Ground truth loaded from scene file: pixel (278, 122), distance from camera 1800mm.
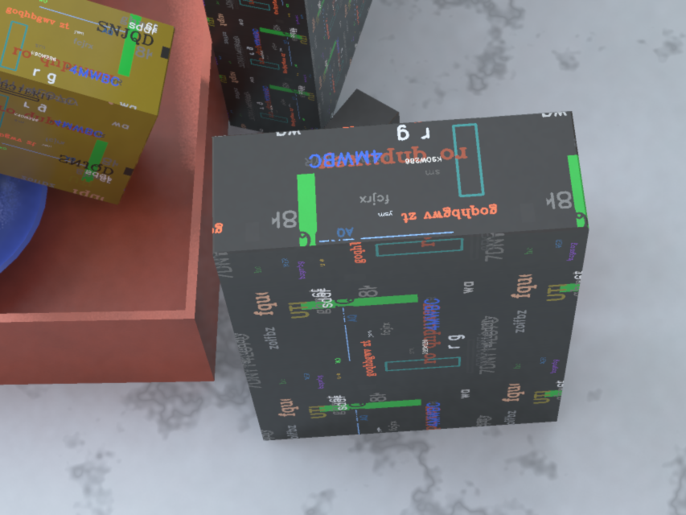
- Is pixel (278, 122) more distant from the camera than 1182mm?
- Yep
